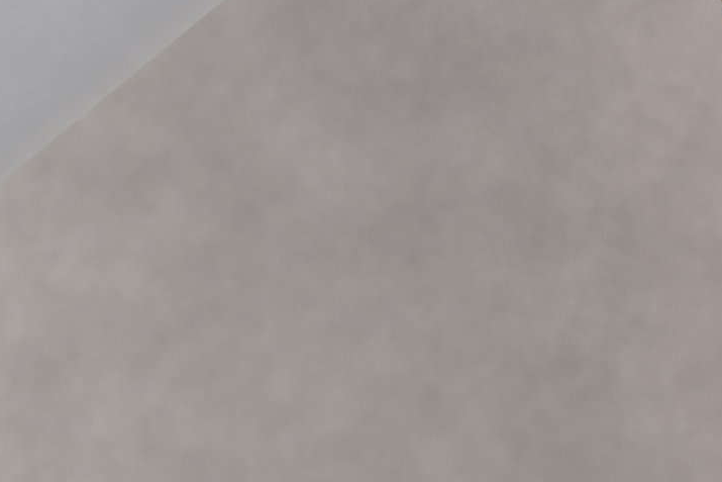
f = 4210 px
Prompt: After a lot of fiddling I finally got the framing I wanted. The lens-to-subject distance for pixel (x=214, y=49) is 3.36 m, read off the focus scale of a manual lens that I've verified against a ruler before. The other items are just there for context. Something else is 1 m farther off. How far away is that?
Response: 4.36 m

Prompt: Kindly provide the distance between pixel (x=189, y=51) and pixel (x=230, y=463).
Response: 0.33 m

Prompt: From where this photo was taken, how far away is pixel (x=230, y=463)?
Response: 3.31 m

